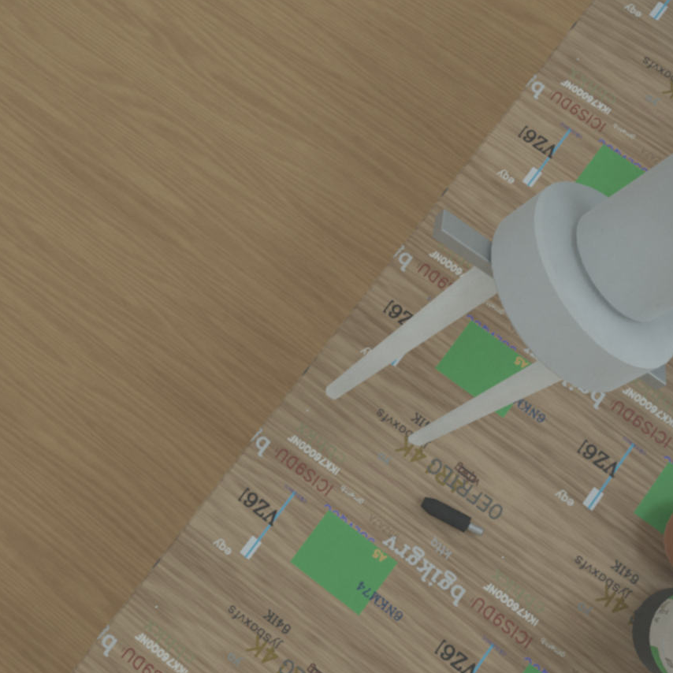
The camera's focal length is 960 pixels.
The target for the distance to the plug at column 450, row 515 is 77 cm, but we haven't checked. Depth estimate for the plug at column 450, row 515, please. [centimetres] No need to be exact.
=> 62
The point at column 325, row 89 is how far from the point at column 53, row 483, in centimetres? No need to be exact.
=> 69
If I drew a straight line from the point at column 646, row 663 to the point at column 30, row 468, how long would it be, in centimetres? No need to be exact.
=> 96
